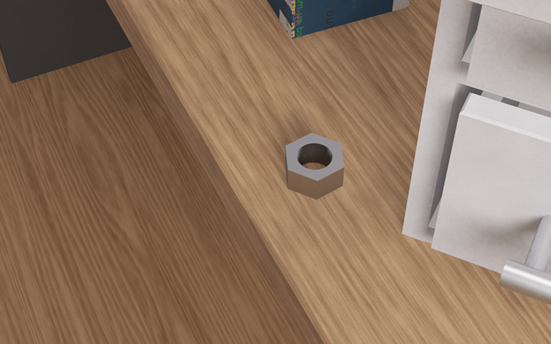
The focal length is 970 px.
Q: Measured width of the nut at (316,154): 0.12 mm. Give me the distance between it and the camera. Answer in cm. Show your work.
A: 0.12 mm can't be right, so I'll go by the picture.
Actual size ≈ 2.7 cm
Opposite edges: (285, 169), (343, 163)
Size in the image = sqrt((343 - 285)^2 + (169 - 163)^2) = 58 px
Distance from the camera = focal length * actual size / size in the image = 970 * 2.7 / 58 = 45.2 cm
